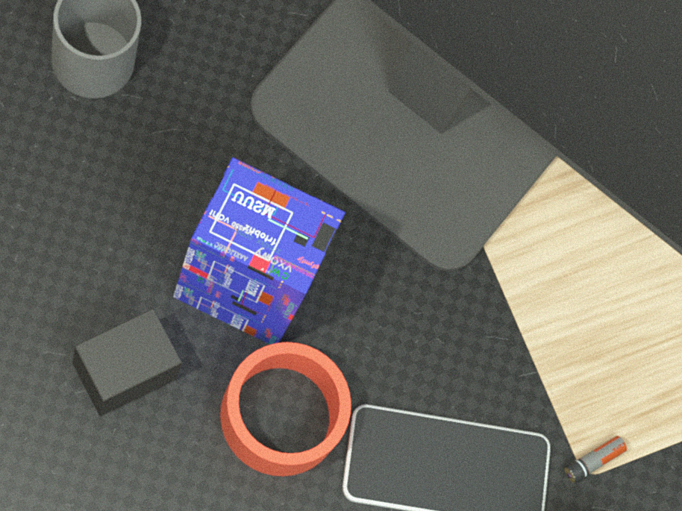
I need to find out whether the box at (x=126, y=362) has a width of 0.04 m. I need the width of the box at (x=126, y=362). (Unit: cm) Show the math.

Distance from the camera ≈ 141.8 cm
Endpoints: (82, 383), (170, 340)
Apparent size = √((170 − 82)² + (383 − 340)²) = 98 px
Focal length ≈ 1920 px
Actual size = distance from the camera × apparent size / focal length = 141.8 × 98 / 1920 = 7.2 cm
